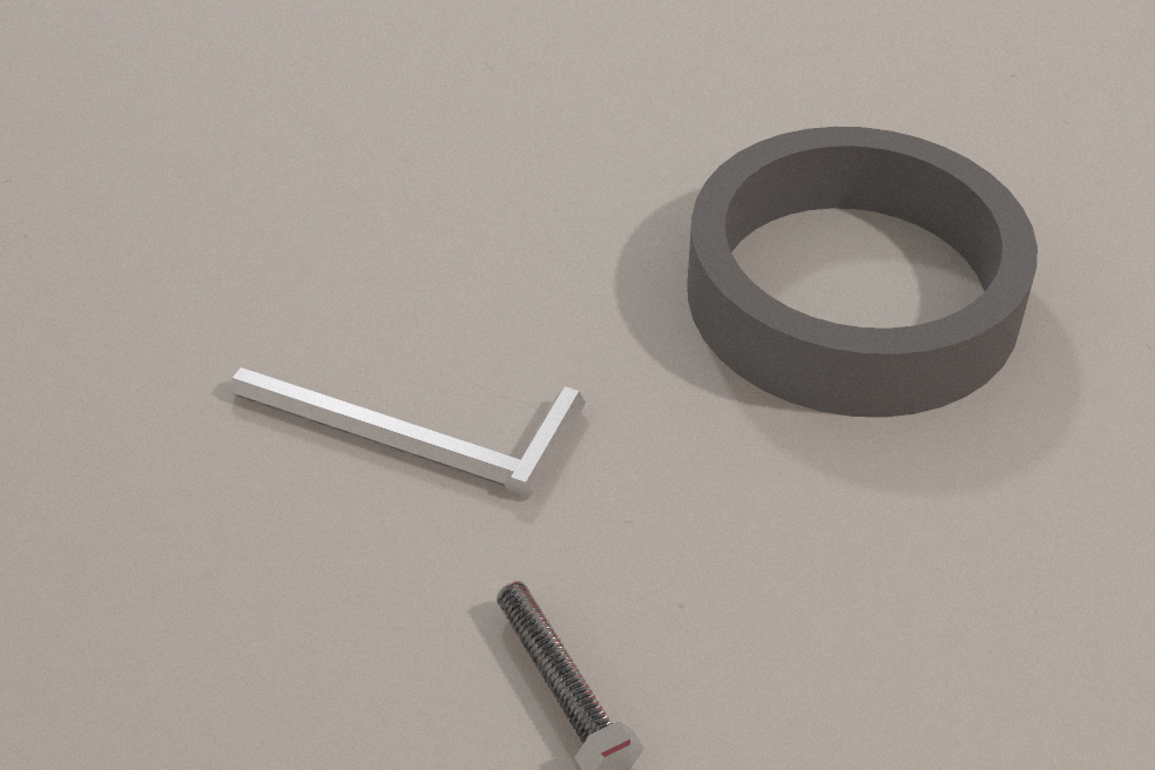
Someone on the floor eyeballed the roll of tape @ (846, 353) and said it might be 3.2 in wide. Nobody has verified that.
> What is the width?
about 3.6 in
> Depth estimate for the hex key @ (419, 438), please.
about 16.1 in
